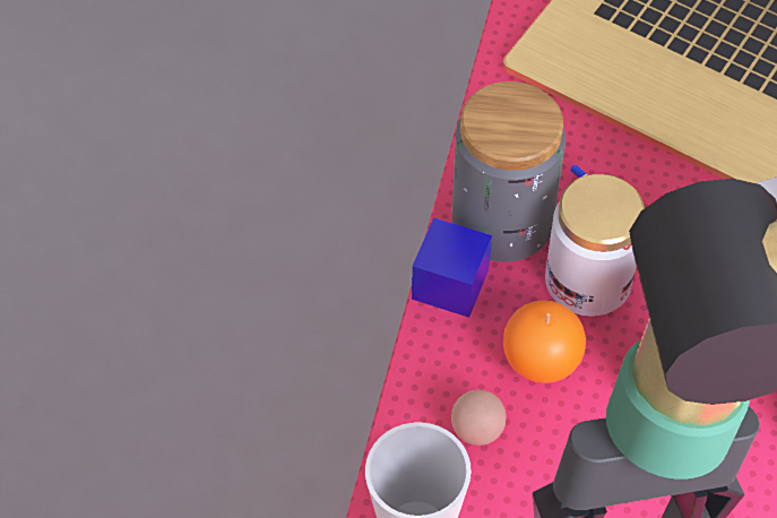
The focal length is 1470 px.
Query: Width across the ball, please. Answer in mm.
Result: 40 mm
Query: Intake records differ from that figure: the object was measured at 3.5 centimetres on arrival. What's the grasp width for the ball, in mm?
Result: 35 mm
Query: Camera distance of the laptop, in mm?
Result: 1191 mm
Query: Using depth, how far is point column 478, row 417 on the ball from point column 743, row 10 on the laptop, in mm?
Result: 440 mm
